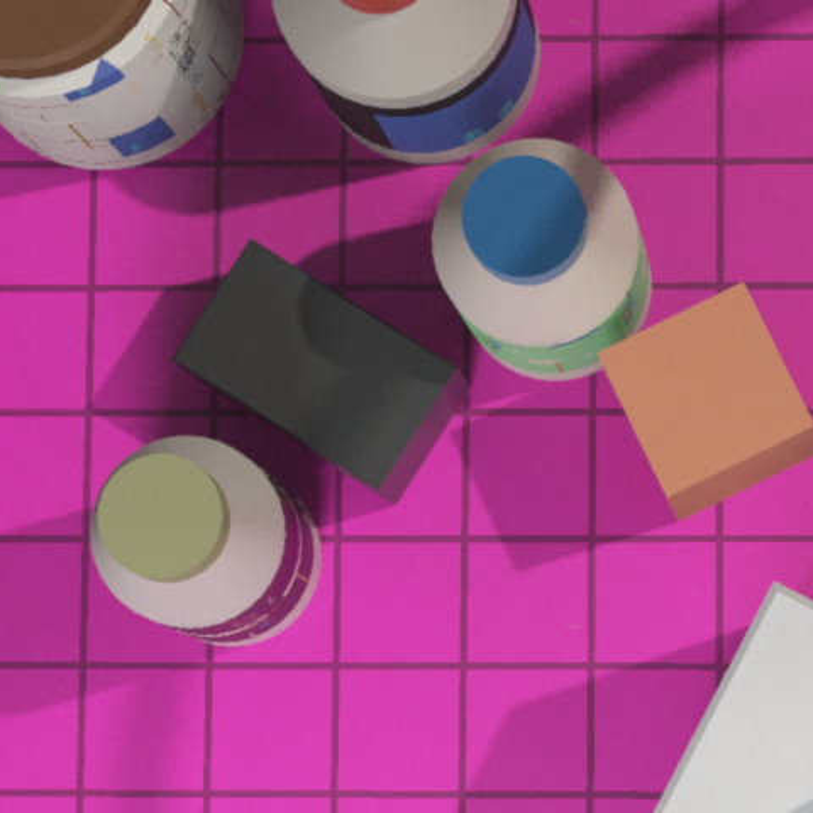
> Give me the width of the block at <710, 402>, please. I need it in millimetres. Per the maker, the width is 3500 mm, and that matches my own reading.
3500 mm can't be right. It looks like about 41 mm.
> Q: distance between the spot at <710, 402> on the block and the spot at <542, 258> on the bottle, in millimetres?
I'd say 66 mm.
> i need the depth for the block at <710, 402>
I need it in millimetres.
I'd say 993 mm.
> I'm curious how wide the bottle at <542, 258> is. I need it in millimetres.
50 mm wide.
